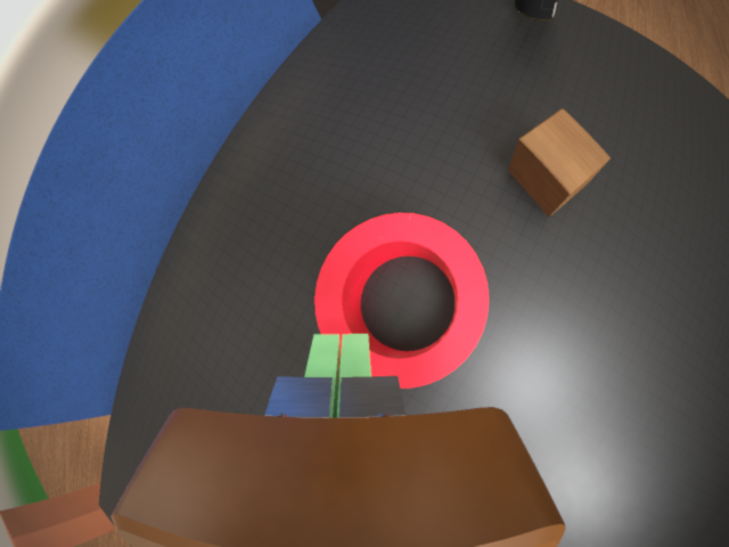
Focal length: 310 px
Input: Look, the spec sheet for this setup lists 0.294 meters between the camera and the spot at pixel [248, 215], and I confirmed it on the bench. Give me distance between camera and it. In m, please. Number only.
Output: 0.294
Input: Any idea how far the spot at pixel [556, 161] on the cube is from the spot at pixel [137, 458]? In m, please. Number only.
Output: 0.573
